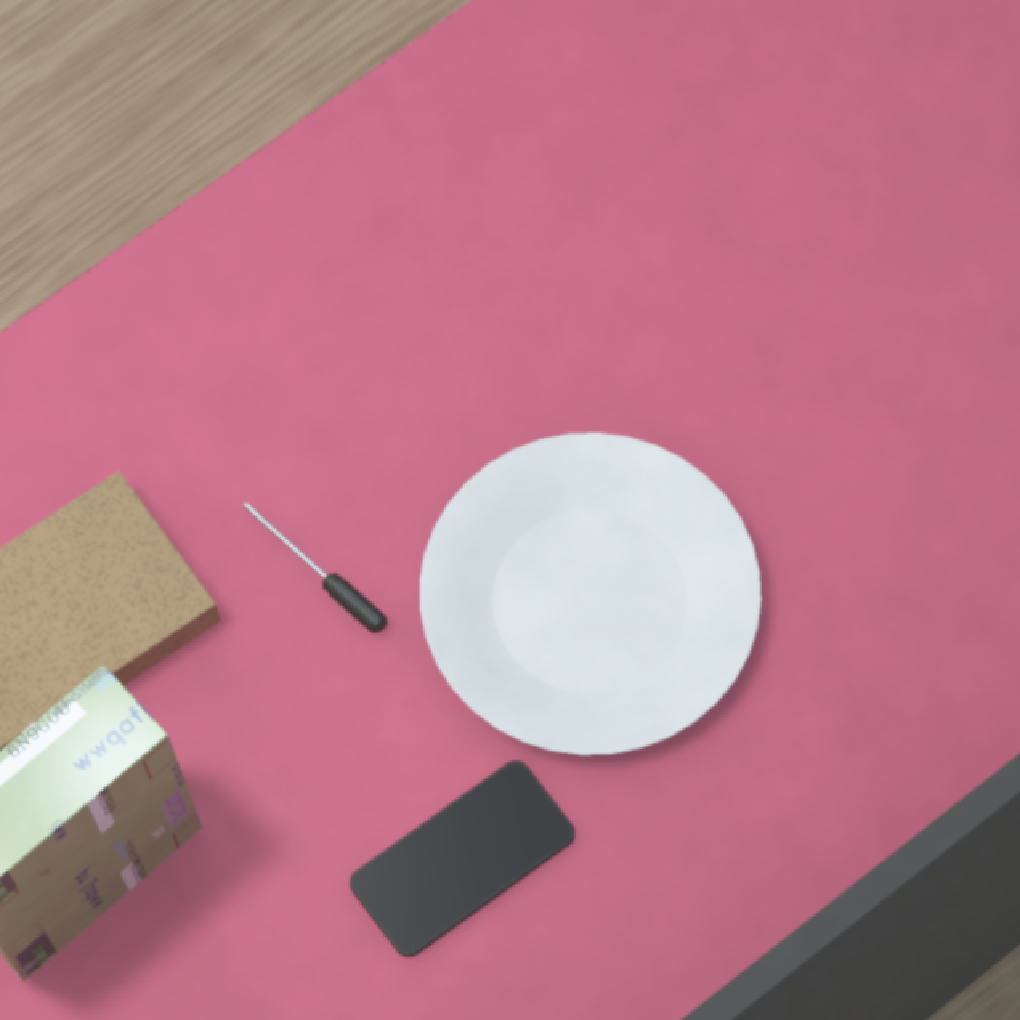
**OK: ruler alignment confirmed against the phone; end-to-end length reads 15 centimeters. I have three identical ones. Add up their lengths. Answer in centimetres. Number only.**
45

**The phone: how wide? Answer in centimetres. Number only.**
7

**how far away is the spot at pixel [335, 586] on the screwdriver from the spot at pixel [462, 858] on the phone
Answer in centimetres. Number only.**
22

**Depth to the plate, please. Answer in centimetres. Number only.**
233

